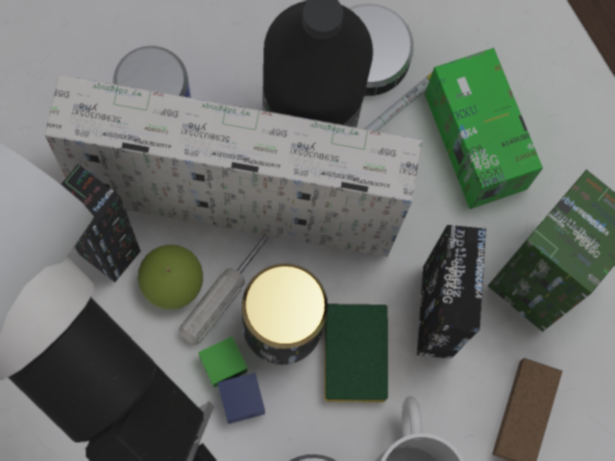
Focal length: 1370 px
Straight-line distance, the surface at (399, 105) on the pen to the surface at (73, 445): 44 cm.
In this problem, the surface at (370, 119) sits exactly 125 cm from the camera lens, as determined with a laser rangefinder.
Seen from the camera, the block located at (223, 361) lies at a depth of 117 cm.
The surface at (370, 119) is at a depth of 125 cm.
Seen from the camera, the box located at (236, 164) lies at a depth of 103 cm.
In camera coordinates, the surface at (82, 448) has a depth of 117 cm.
